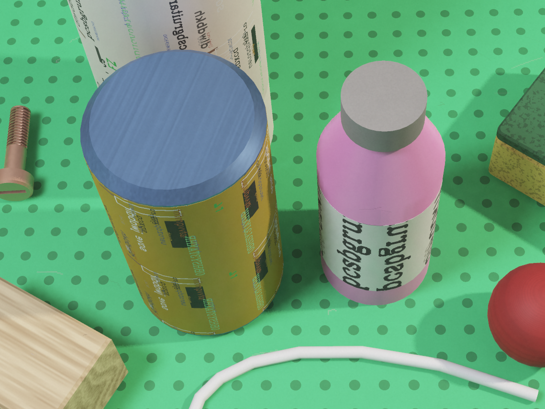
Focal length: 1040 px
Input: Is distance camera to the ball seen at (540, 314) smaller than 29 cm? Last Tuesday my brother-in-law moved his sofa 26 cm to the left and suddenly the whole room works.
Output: No
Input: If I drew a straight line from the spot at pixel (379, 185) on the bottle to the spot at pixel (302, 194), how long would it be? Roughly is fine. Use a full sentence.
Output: The distance from the spot at pixel (379, 185) on the bottle to the spot at pixel (302, 194) is 11 cm.
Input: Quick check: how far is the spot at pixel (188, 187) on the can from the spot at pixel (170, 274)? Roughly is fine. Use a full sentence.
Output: In the real scene, the spot at pixel (188, 187) on the can and the spot at pixel (170, 274) are separated by 6 cm, point to point.
